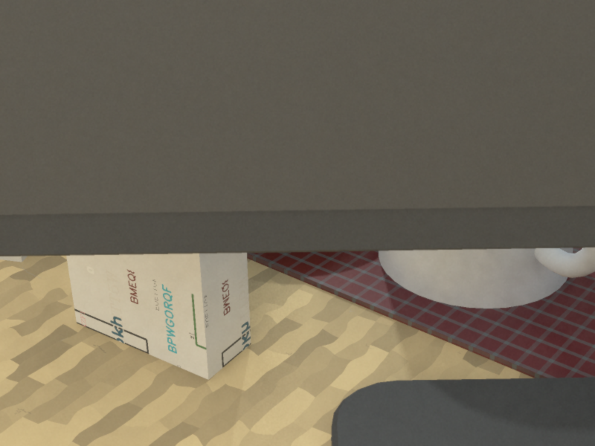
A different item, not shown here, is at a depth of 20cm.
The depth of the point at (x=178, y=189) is 21cm.
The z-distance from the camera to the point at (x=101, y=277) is 37cm.
